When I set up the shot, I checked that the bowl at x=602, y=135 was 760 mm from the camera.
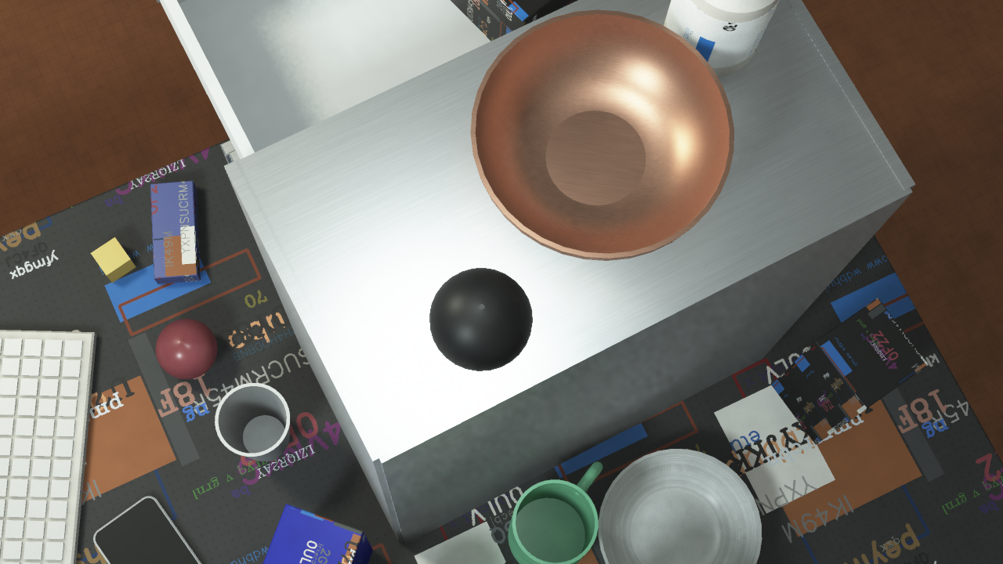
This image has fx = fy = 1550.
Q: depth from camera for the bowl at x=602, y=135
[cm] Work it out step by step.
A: Distance = 76.0 cm (given)
There's nothing to calculate: the depth is 76.0 cm.
